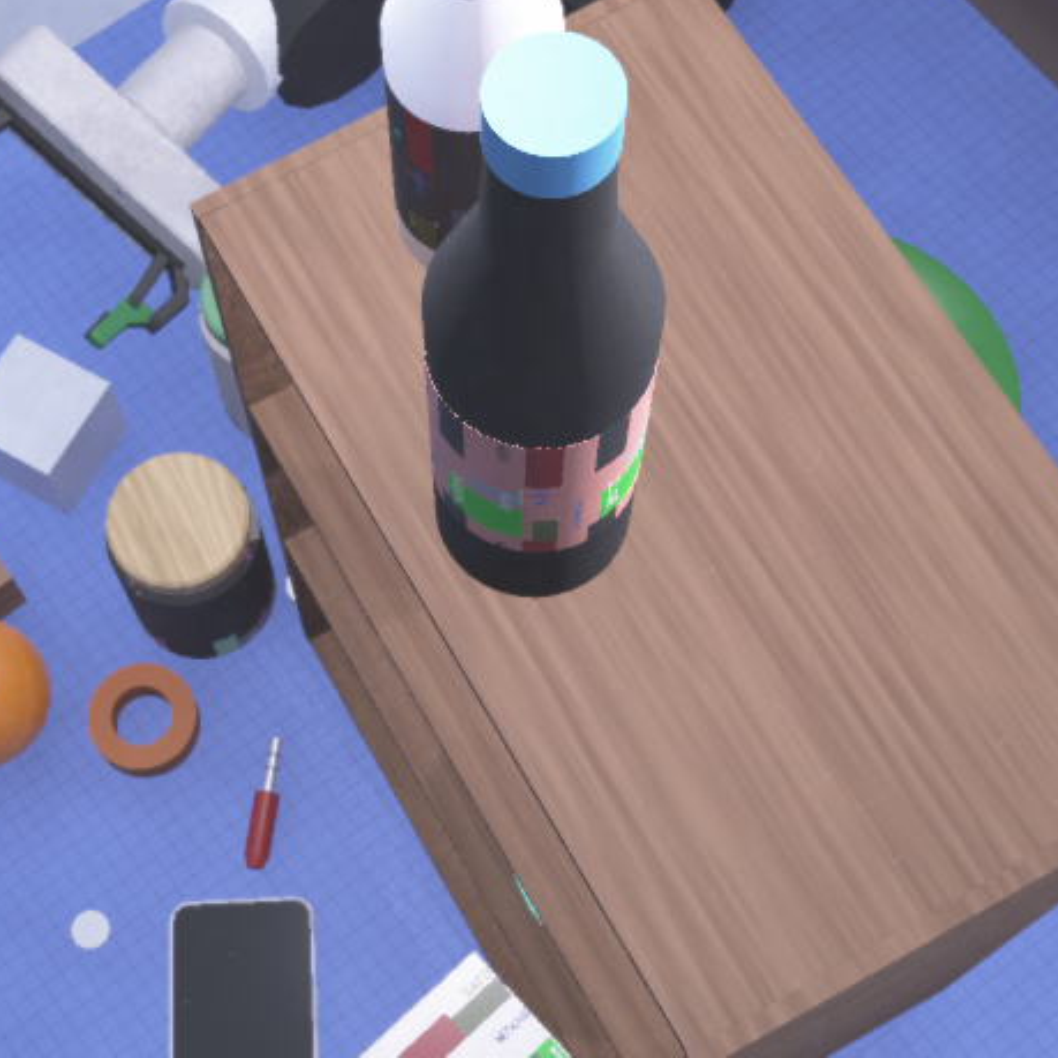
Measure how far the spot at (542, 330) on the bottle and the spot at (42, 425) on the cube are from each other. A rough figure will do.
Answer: 66 centimetres
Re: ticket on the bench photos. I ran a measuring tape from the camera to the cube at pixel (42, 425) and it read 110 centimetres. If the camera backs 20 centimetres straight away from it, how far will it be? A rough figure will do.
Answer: 130 centimetres
